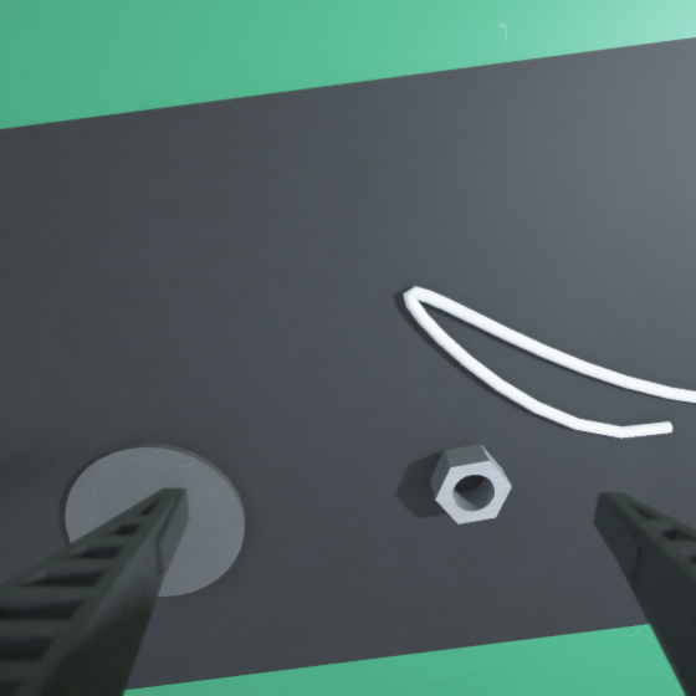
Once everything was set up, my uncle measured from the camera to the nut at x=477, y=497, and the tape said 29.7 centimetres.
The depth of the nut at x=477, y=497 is 29.7 centimetres.
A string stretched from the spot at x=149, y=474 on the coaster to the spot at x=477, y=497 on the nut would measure 16.8 centimetres.
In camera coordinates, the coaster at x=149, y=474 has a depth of 29 centimetres.
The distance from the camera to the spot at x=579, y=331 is 27.8 centimetres.
